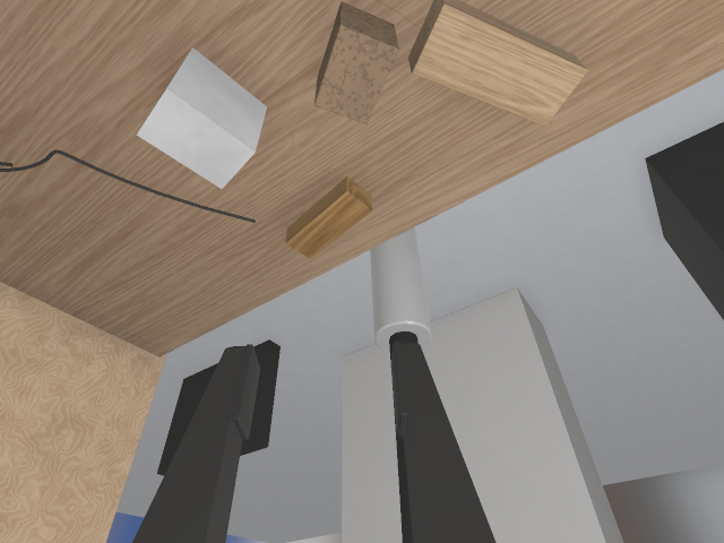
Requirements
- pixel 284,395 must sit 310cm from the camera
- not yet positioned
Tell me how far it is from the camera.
Around 235.4cm.
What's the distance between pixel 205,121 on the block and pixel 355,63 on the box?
About 12.3cm, straight-line.
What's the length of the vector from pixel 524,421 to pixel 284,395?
About 137.3cm apart.
